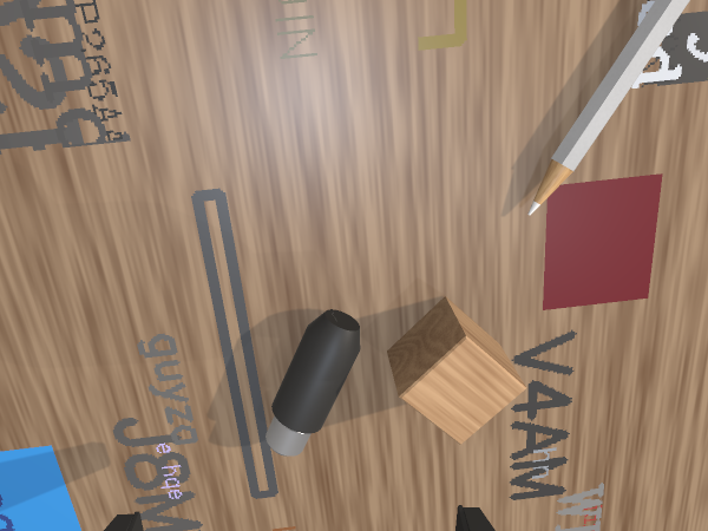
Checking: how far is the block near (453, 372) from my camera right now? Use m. 0.172 metres
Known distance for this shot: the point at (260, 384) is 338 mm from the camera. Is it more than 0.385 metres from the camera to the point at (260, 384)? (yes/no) no
